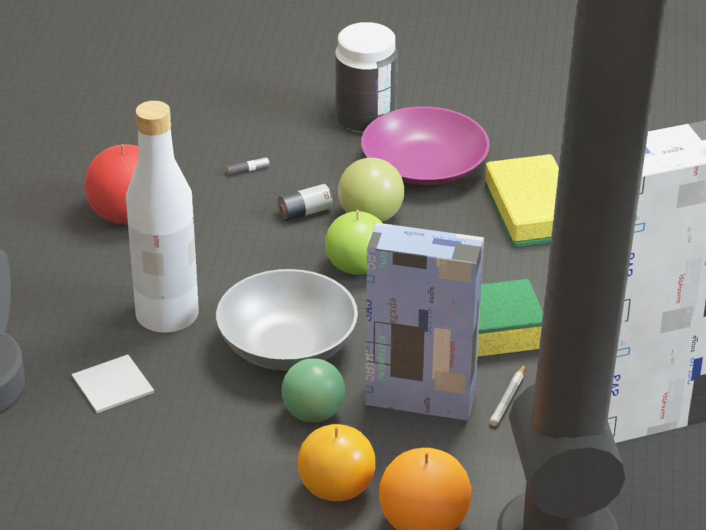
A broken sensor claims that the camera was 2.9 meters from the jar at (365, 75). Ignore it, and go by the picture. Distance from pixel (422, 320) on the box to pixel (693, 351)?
About 0.24 meters
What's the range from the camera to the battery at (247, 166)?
About 2.05 meters
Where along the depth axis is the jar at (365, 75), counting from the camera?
About 2.06 meters
